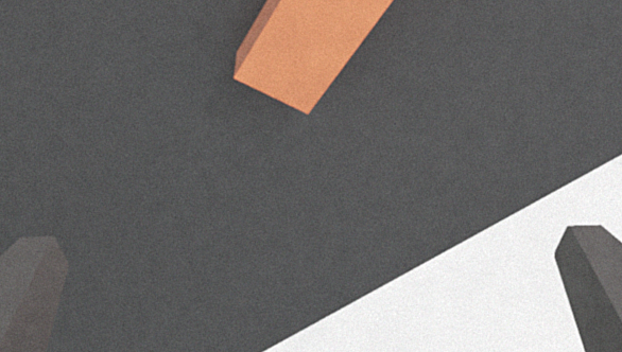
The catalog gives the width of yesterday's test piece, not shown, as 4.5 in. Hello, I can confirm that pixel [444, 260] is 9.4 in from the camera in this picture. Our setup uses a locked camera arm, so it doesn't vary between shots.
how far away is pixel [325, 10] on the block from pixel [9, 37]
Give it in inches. I get 3.6 in.
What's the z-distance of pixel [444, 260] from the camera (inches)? According to the information above, 9.4 in.
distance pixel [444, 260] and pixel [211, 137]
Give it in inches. I get 4.4 in.
